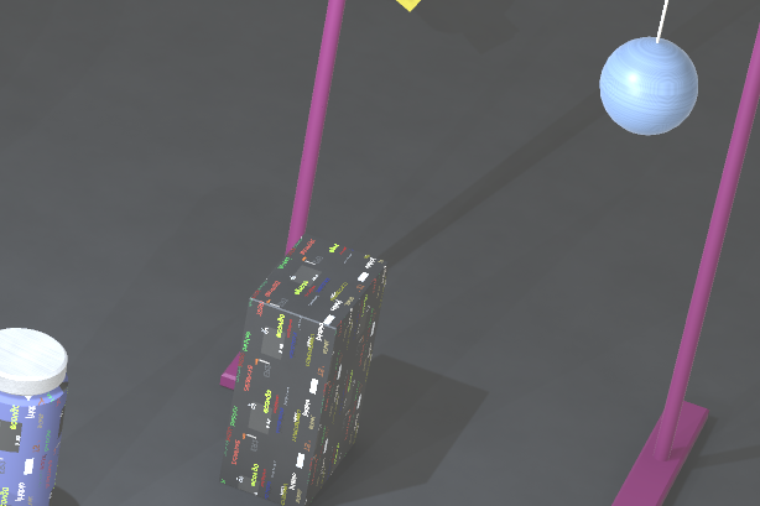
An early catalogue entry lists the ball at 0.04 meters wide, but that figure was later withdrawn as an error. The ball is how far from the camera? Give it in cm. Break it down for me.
True size: about 6.5 cm
Opposite edges: (600, 85), (697, 85)
Apparent size = 697 - 600 = 97 px
Focal length: about 3510 px
Depth = focal length * true size / apparent size = 3510 * 6.5 / 97 = 235.2 cm
